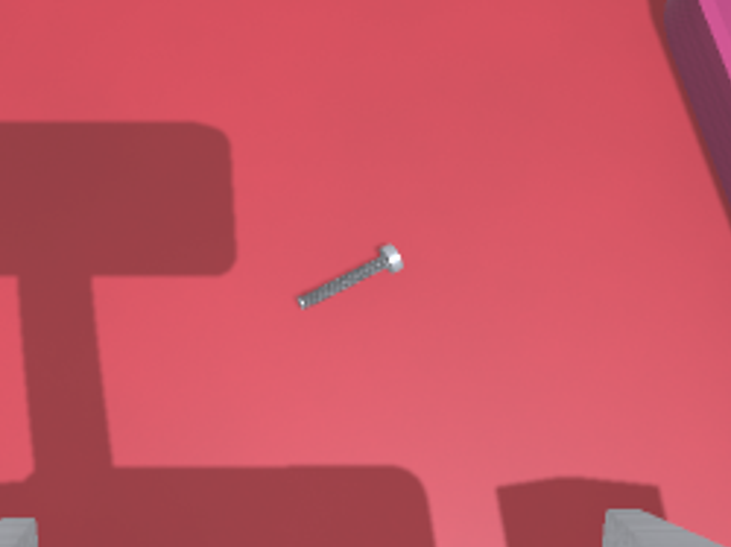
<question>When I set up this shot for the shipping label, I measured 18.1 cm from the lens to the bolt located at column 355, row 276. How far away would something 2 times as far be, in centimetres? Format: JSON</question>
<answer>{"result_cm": 36.2}</answer>
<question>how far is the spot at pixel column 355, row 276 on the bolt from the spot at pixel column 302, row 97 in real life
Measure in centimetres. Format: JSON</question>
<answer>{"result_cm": 4.4}</answer>
